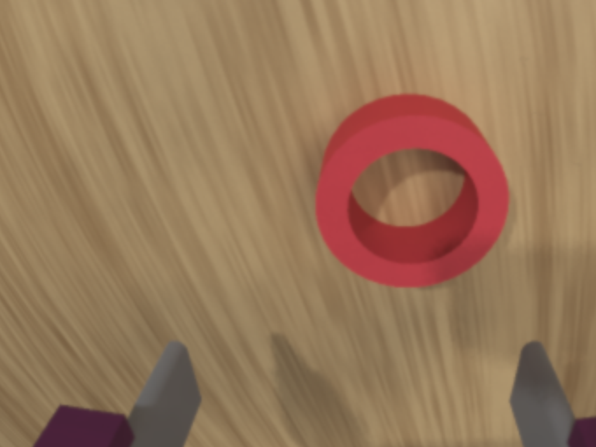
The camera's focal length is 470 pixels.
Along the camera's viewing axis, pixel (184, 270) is 153 millimeters out.
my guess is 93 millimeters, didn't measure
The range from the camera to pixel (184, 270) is 153 millimeters.
